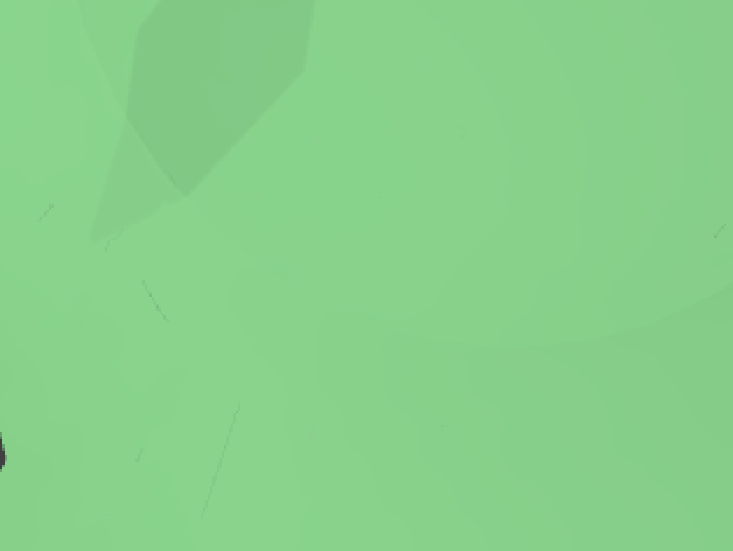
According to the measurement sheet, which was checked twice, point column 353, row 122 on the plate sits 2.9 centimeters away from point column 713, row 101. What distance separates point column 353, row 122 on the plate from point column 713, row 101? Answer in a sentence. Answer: I get 2.9 centimeters.
